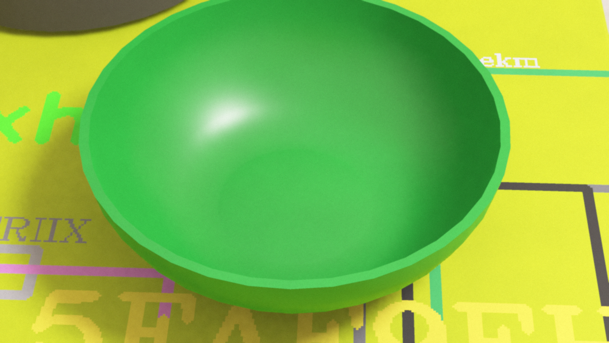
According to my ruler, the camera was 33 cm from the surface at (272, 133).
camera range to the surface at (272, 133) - 33 cm
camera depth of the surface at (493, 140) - 29.3 cm
